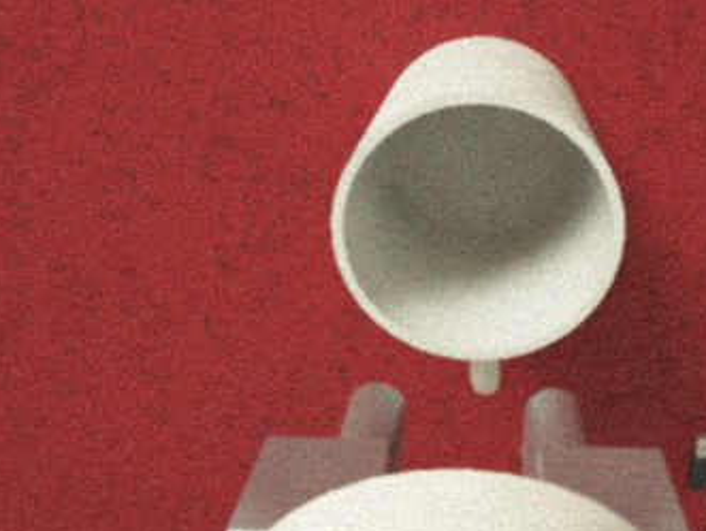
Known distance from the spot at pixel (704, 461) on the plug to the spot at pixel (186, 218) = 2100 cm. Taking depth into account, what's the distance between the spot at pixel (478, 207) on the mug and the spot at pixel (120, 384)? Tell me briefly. Around 20.5 cm.
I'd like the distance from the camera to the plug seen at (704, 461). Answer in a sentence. I'd estimate 32 cm.
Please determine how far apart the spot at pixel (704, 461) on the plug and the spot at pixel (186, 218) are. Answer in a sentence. It looks closer to 27.5 cm, so I'd double-check that 2100 cm.
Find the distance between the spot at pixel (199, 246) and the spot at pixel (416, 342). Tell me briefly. Somewhere around 14.5 cm.
